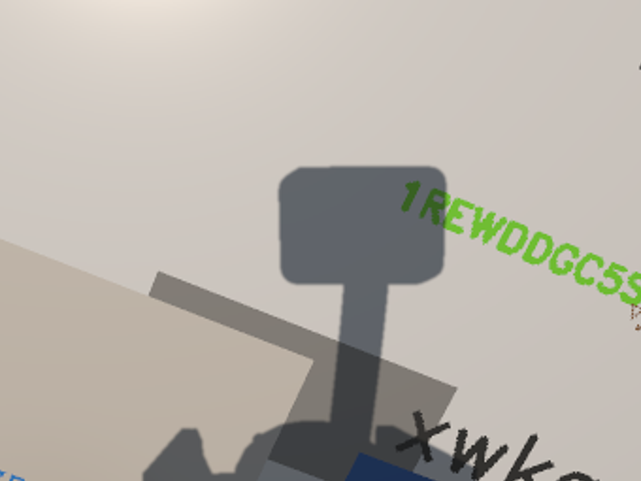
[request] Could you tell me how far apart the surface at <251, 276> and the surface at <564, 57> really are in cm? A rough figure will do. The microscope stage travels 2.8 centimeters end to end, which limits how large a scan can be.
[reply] About 13 centimeters
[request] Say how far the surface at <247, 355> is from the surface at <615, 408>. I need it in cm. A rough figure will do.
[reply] About 14 centimeters
